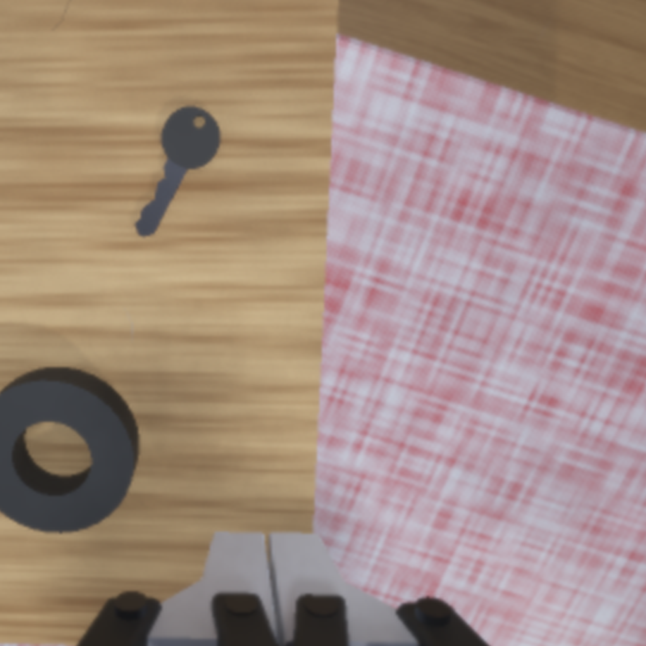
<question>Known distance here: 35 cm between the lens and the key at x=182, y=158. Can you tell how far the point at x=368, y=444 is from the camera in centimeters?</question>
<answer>40.4</answer>
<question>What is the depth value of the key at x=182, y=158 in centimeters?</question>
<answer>35</answer>
